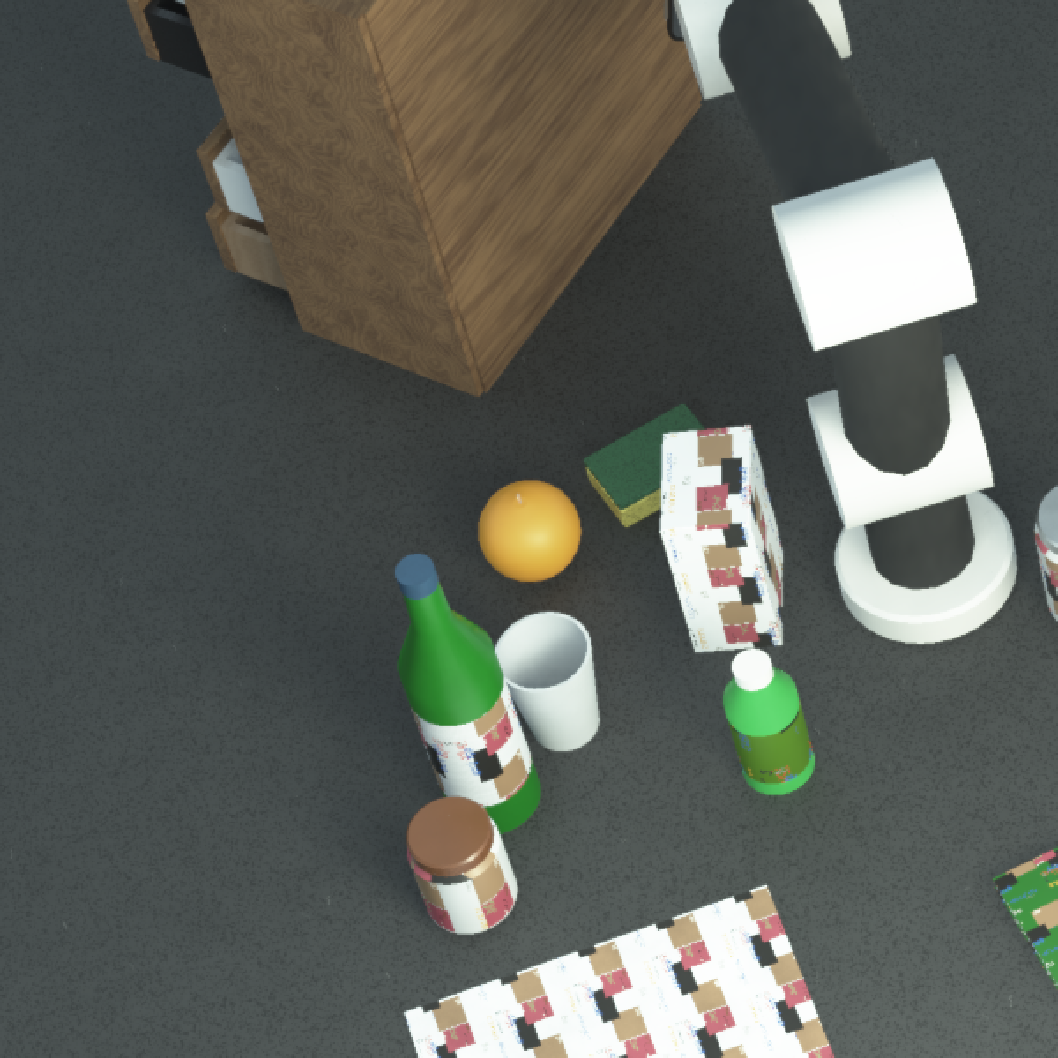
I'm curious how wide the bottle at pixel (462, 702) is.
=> In reality, the bottle at pixel (462, 702) is 7 centimeters wide.
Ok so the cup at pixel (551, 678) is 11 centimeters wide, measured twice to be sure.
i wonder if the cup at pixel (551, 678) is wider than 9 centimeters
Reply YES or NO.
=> YES.
